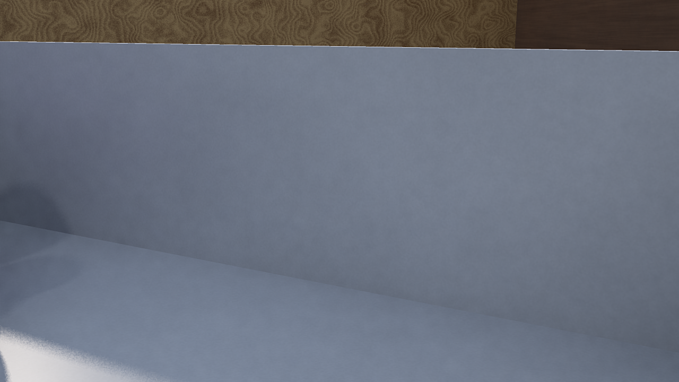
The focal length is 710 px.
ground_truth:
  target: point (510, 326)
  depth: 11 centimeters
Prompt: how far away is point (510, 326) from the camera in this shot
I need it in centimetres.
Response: 11 centimeters.

